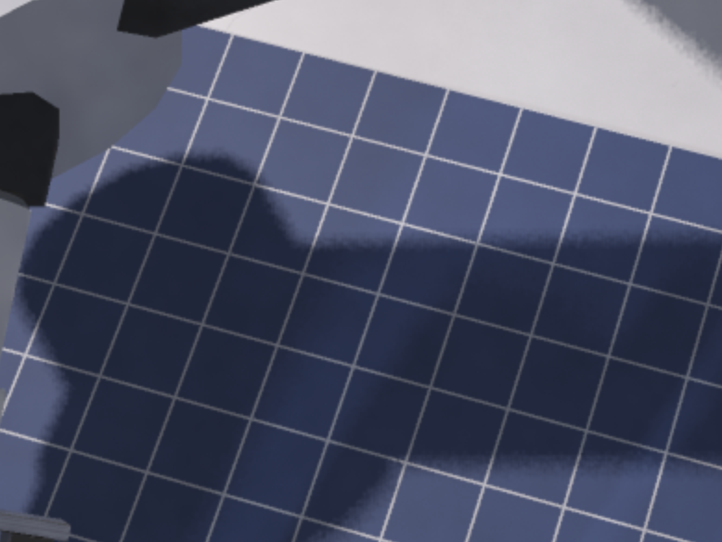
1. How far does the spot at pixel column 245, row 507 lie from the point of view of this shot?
~68.4 cm
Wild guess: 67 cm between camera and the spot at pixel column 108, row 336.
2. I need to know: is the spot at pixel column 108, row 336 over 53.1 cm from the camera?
yes
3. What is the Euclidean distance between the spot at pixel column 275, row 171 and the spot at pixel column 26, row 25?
~20.6 cm
